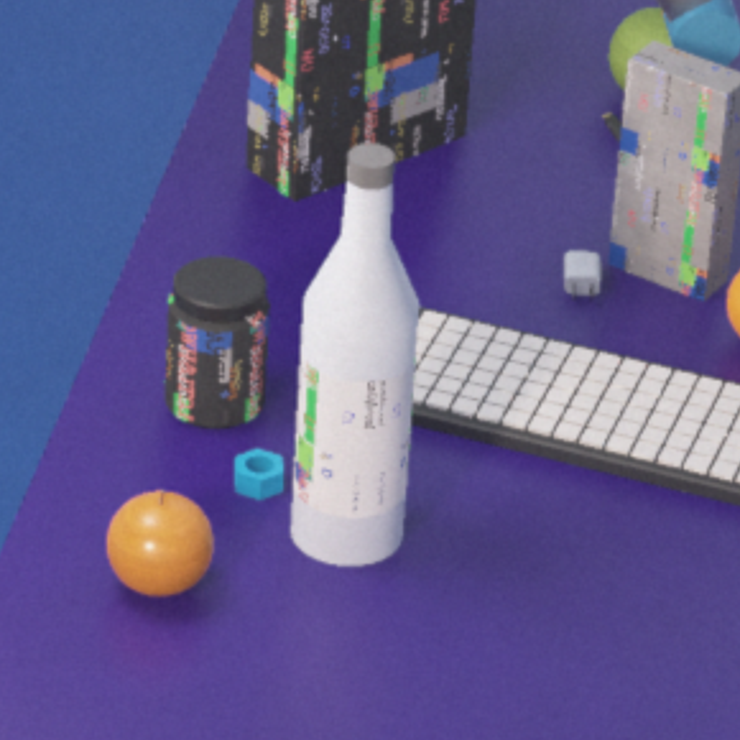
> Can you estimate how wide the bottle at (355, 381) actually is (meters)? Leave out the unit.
0.07
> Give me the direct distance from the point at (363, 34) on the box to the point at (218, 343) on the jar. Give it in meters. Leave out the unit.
0.36
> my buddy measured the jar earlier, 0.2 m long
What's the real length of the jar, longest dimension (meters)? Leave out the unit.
0.2
